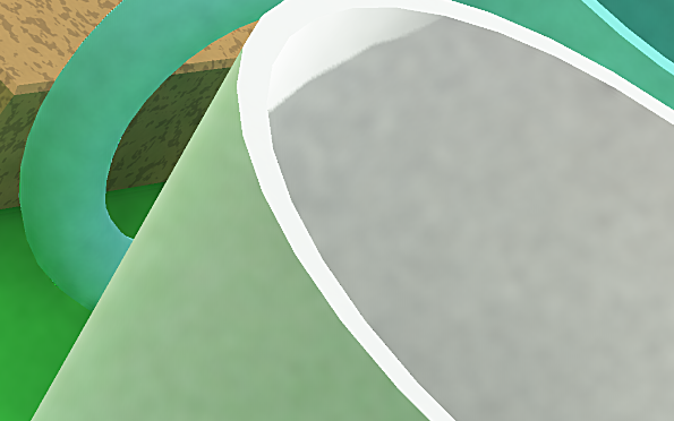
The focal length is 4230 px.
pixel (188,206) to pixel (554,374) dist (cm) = 7
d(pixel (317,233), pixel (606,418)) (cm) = 4
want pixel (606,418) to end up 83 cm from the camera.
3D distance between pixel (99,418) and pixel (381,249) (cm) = 5
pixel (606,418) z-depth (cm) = 41
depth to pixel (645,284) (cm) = 41
